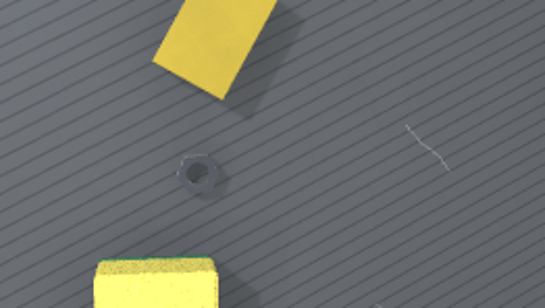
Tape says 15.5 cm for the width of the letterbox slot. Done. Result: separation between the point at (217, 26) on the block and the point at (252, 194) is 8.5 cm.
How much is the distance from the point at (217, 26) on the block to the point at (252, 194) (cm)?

8.5 centimetres.

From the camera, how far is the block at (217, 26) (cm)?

35.7 centimetres.

